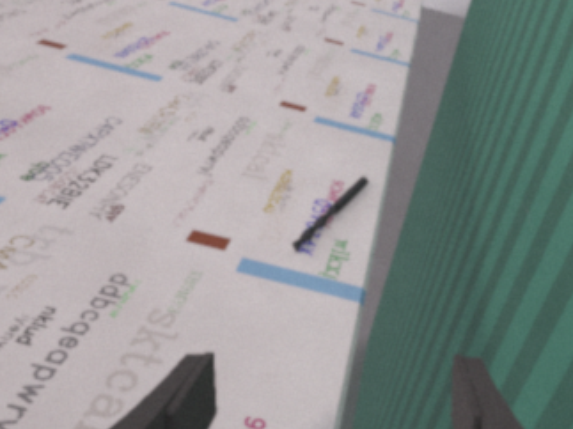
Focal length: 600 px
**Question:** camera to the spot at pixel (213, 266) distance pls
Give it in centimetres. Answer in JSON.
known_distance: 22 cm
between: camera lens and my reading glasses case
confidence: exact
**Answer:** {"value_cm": 23.6}

